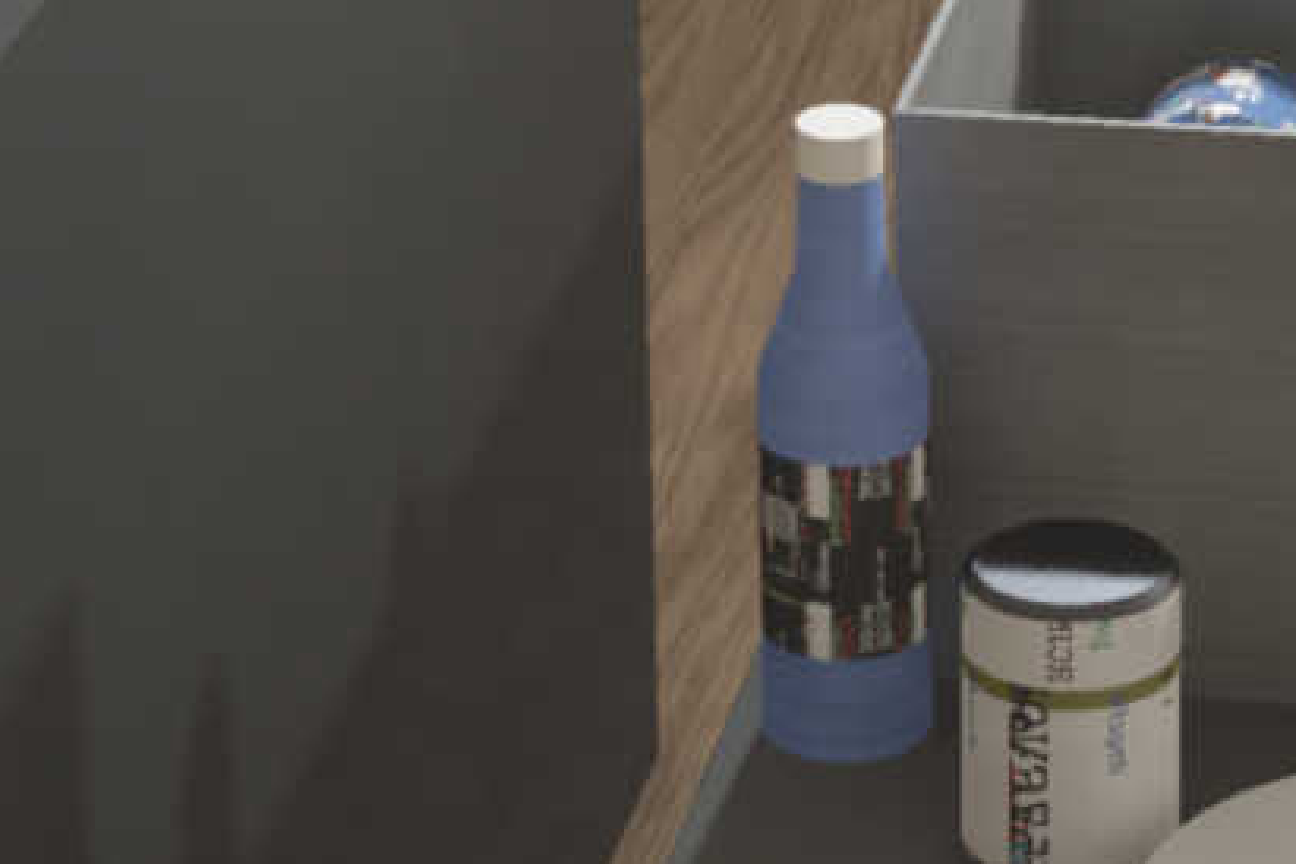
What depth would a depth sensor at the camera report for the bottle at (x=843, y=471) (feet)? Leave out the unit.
7.6
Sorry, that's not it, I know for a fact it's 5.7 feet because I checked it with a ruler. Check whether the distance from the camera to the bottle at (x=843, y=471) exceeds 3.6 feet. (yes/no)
yes
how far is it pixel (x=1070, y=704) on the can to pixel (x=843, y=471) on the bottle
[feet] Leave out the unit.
0.3
